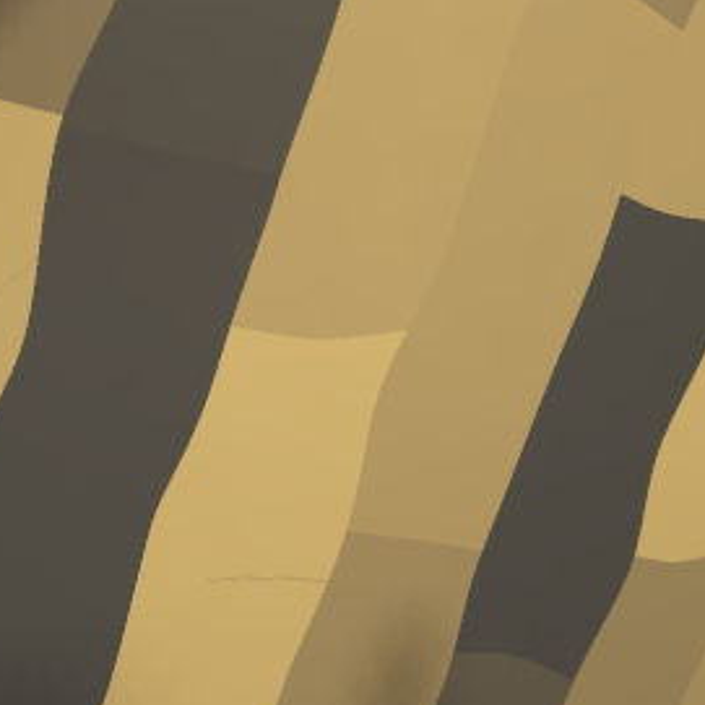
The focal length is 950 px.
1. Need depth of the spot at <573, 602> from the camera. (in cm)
24
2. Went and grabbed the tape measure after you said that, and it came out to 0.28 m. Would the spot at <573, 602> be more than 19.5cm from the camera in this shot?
Yes
